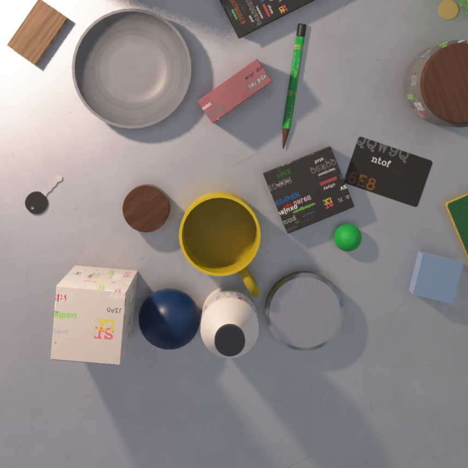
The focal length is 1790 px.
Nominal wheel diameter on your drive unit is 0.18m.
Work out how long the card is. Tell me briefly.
Along its longest axis, the card measures 0.09m.
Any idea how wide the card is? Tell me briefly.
The card measures 0.05m across.
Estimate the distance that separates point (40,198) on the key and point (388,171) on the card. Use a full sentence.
In the real scene, point (40,198) on the key and point (388,171) on the card are separated by 0.38m, point to point.
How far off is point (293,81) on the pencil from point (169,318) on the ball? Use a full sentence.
Between point (169,318) on the ball and point (293,81) on the pencil, the distance is 0.29m.
